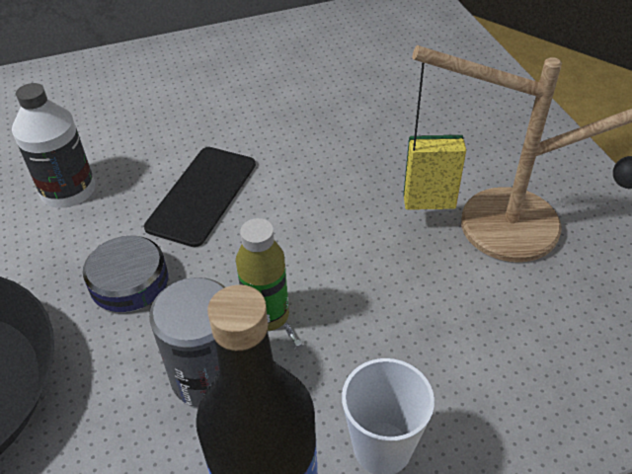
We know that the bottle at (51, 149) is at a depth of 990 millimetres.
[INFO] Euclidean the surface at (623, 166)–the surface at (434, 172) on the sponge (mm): 253
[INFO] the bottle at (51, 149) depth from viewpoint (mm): 990
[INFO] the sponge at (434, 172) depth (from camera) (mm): 936
